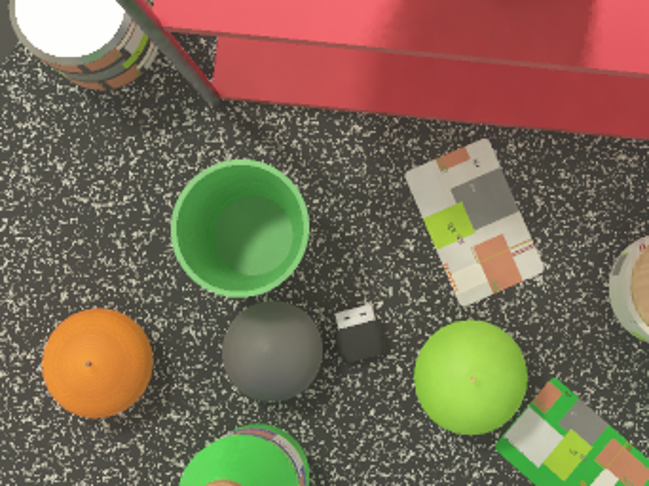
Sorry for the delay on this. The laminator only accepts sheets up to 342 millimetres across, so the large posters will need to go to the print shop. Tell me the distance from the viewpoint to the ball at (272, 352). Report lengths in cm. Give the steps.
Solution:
True size ≈ 5.5 cm
Edges: (222, 352), (321, 352)
Apparent size = 321 − 222 = 99 px
Focal length ≈ 1960 px
Depth = focal length × true size / apparent size = 1960 × 5.5 / 99 = 108.9 cm
